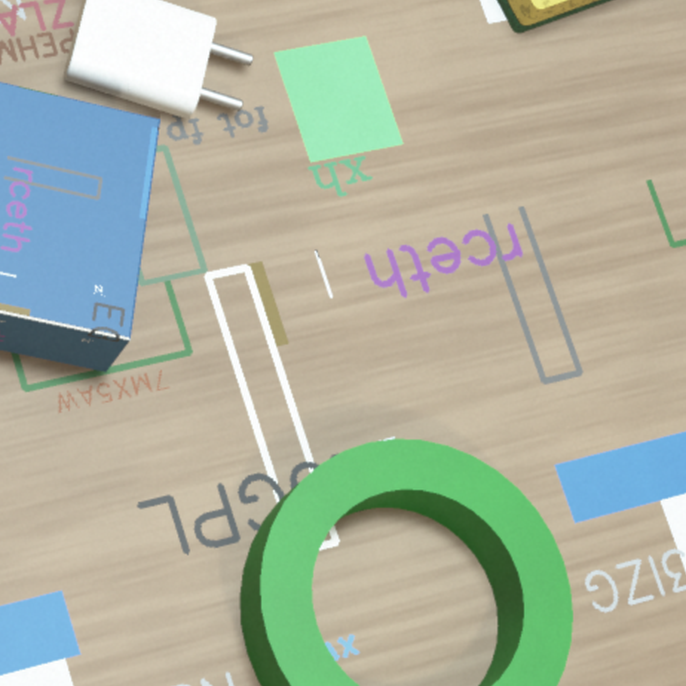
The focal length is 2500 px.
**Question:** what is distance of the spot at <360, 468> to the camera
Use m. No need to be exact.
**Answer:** The camera is separated from the spot at <360, 468> by 0.85 metres.

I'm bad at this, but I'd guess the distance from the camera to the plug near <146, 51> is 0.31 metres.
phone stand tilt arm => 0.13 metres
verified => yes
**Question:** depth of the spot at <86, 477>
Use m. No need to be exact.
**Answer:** The range from the camera to the spot at <86, 477> is 0.84 metres.

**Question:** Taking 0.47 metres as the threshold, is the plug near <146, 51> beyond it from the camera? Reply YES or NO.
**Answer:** YES

